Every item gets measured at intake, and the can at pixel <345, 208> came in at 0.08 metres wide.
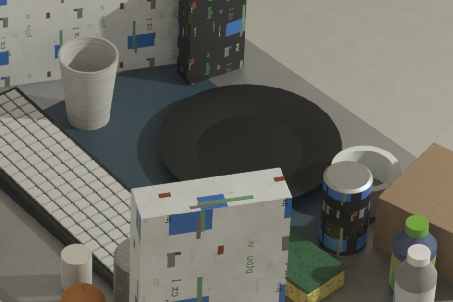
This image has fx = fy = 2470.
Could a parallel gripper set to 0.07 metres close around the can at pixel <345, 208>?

No.

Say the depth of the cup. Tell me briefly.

4.2 metres.

